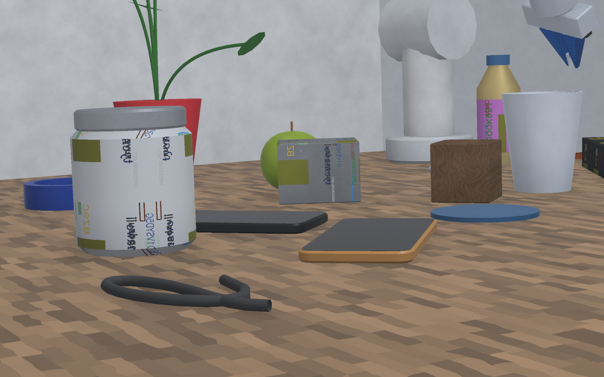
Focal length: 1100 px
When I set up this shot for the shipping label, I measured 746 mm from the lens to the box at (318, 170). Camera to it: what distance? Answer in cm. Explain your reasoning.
Distance ≈ 74.6 cm (your figure)
Answer: 74.6 cm
